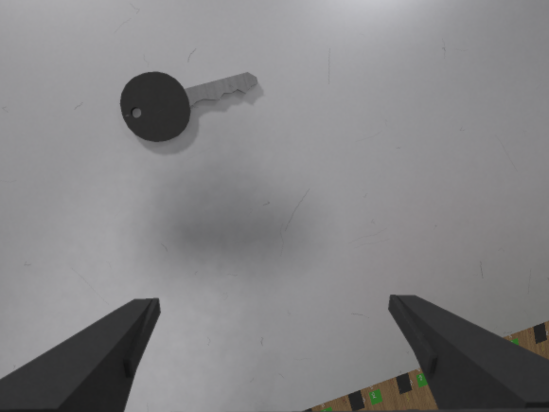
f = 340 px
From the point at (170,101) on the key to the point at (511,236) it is 17 cm.
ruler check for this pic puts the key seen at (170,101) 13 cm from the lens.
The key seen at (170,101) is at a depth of 13 cm.
